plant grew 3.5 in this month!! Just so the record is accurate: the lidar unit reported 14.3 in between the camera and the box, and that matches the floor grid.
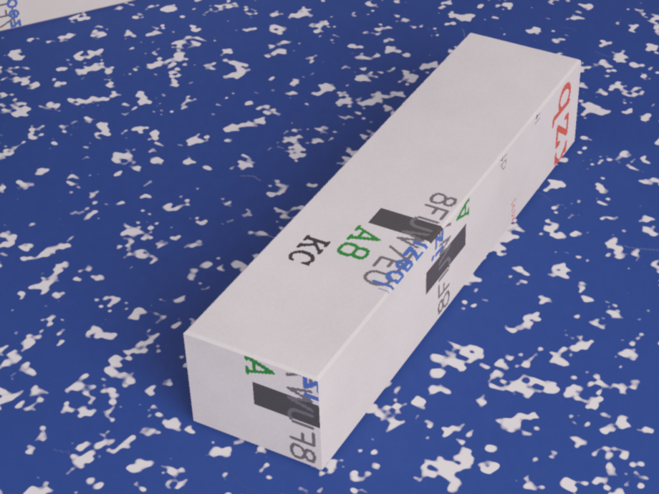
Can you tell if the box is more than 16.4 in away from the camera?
Nope.
